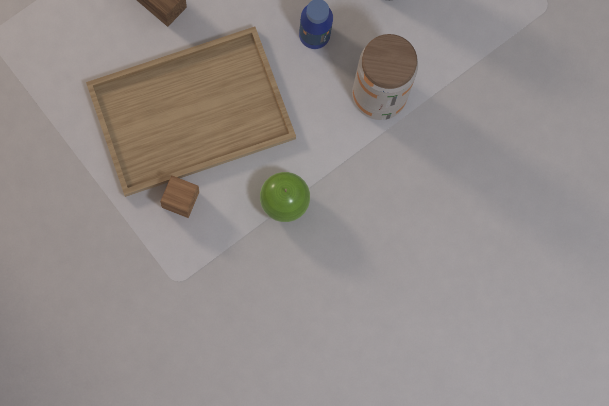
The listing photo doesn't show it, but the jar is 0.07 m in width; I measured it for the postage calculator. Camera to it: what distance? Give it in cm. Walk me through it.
Real size ~ 7.0 cm (given)
Edge pixels: (357, 70), (412, 83)
Size in the image = sqrt((412 - 357)**2 + (83 - 70)**2) = 57 px
Focal length ~ 1410 px
Distance = focal length * real size / size in the image = 1410 * 7.0 / 57 = 173.2 cm
